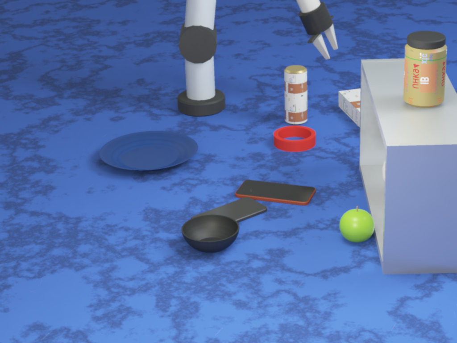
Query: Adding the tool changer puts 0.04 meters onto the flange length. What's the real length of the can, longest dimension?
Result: 0.14 meters or so.
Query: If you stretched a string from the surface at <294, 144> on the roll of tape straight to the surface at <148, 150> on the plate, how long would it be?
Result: 0.33 meters
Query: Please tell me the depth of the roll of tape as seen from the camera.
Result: I'd say 2.27 meters.
